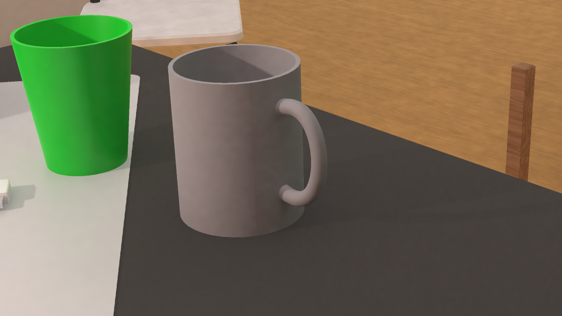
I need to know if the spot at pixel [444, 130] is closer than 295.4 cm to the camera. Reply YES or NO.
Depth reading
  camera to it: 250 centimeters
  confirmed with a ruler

YES

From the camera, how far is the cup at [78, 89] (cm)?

approx. 57.3 cm

